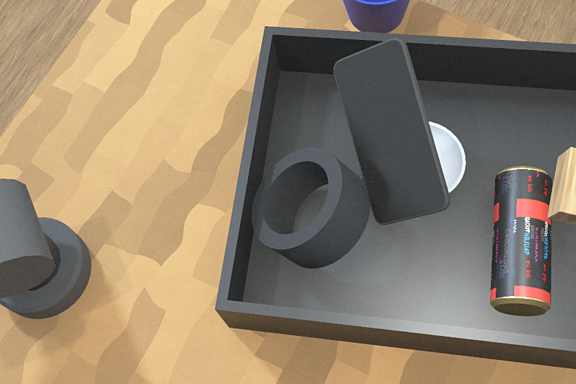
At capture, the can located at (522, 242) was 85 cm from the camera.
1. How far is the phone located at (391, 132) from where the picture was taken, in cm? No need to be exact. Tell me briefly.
85 cm.
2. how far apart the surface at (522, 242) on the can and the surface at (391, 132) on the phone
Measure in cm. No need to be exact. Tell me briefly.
It comes to 19 cm.
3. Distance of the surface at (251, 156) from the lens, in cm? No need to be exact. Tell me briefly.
It's 90 cm away.
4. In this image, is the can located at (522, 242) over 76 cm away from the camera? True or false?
True
